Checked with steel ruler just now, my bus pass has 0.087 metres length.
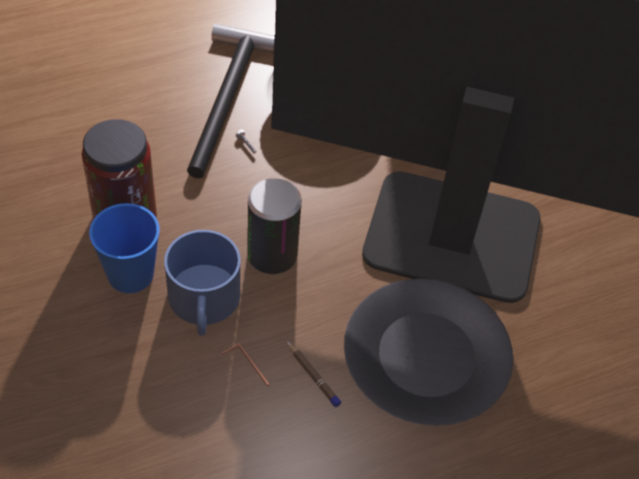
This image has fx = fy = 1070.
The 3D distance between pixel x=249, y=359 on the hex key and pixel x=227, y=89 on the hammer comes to 0.4 metres.
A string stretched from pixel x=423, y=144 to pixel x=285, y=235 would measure 0.2 metres.
